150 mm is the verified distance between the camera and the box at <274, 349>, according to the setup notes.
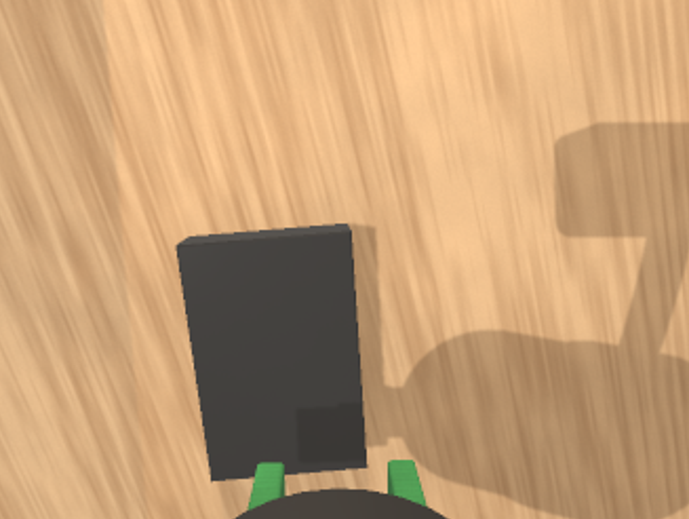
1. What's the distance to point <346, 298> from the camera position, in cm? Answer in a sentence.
Relative to the camera, point <346, 298> sits at a depth of 14.9 cm.
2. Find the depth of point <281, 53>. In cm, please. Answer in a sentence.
The camera sees point <281, 53> at a depth of 15.2 cm.
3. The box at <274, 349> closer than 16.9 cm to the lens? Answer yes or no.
yes
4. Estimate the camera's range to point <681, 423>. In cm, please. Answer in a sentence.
Point <681, 423> sits 18.4 cm from the camera.
